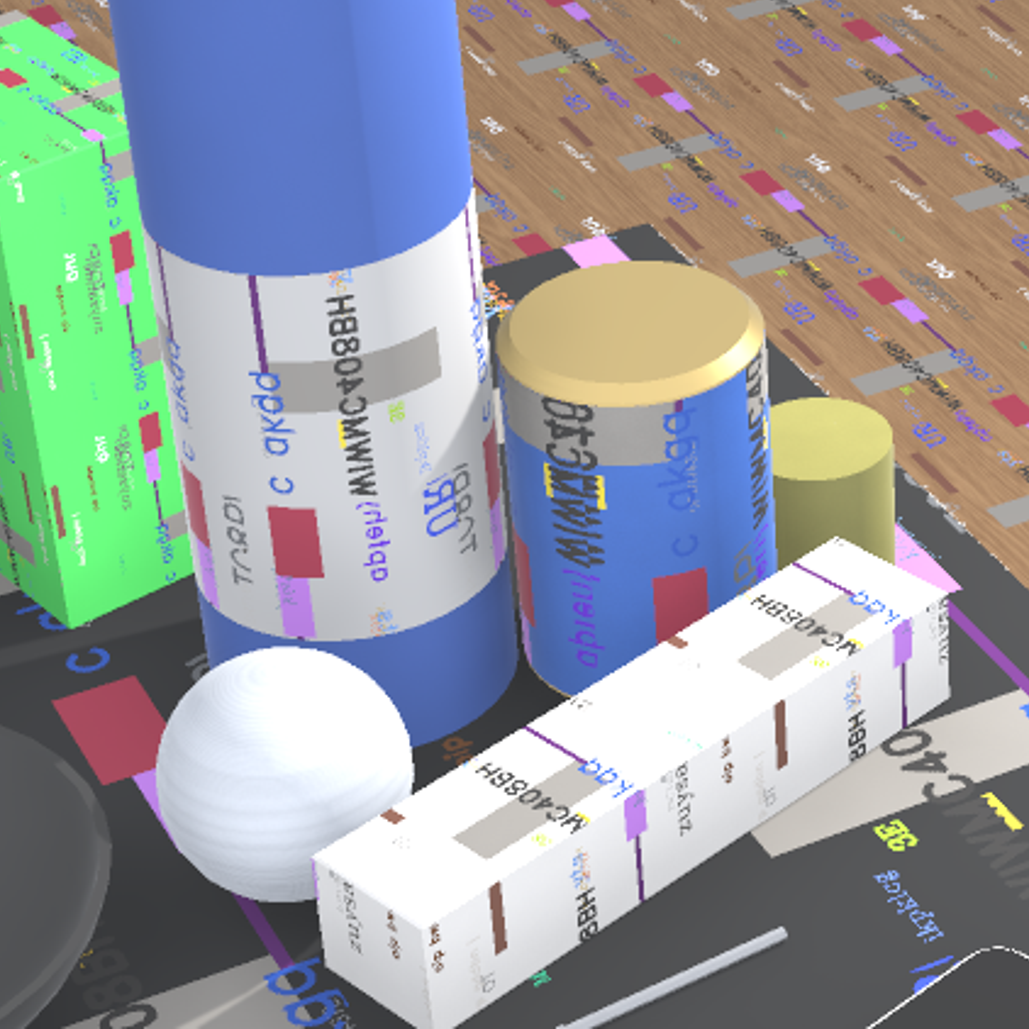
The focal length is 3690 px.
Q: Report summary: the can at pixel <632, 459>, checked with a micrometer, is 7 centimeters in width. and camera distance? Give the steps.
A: Real span = 7.0 cm, as given
Opposite edges: (511, 487), (770, 462)
Span in pixels = √((770 - 511)² + (487 - 462)²) = 260 px
Distance from the camera = focal length · real span / span in pixels = 3690 · 7.0 / 260 = 99.3 cm
